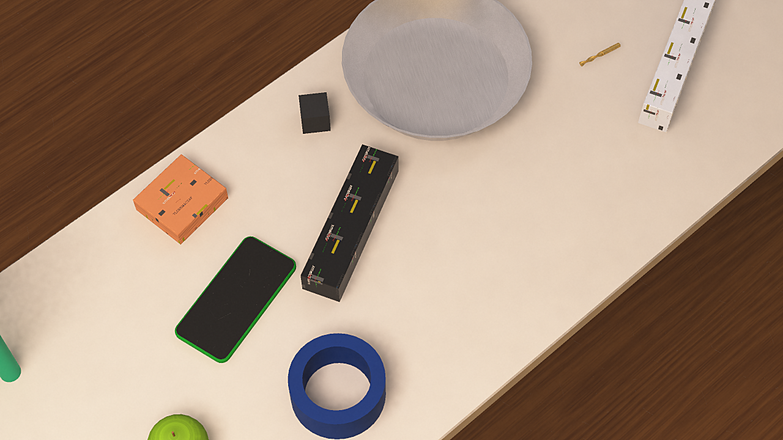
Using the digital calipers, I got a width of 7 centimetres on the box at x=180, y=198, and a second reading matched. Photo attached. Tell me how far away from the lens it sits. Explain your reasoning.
Real size ≈ 7.0 cm (as stated)
Edges: (154, 224), (206, 173)
Size in the image = √((206 − 154)² + (224 − 173)²) = 73 px
Focal length ≈ 1370 px
Depth = focal length × real size ÷ size in the image = 1370 × 7.0 ÷ 73 = 131.4 cm
